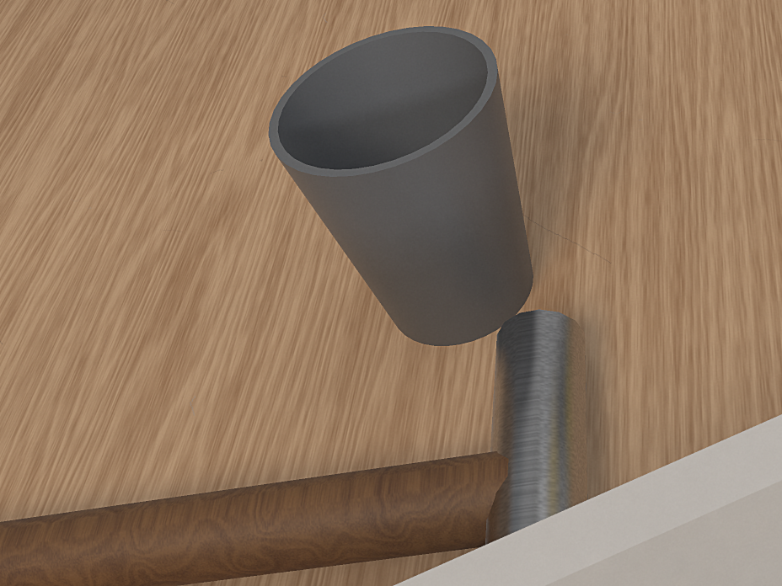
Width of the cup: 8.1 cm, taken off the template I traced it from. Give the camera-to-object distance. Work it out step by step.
True size ≈ 8.1 cm (from the question)
Endpoints: (339, 244), (507, 126)
Size in the image = √((507 - 339)² + (244 - 126)²) = 205 px
Focal length ≈ 1280 px
Distance from the camera = focal length · true size / size in the image = 1280 · 8.1 / 205 = 50.6 cm
